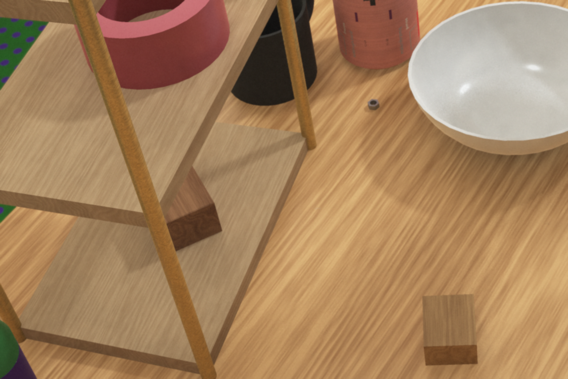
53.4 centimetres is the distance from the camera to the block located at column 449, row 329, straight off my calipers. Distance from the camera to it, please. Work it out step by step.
Distance from the camera = 53.4 cm (as stated)
There's nothing to calculate: the depth is 53.4 cm.
